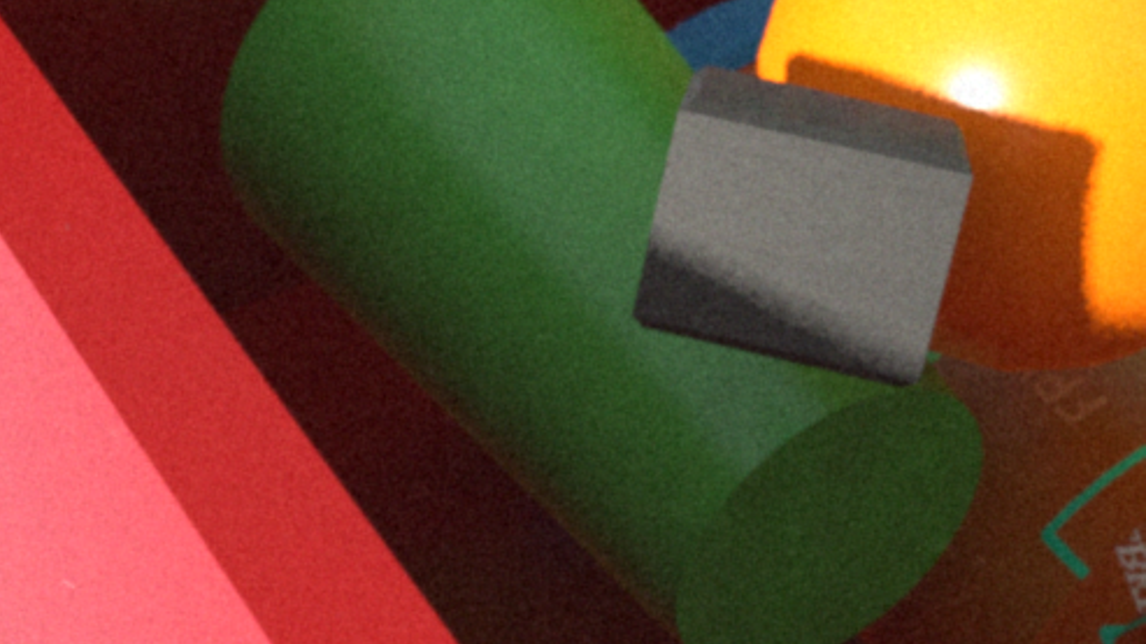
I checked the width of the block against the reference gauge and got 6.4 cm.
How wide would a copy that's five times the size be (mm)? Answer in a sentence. Going by the figure you gave, it's 320 mm.
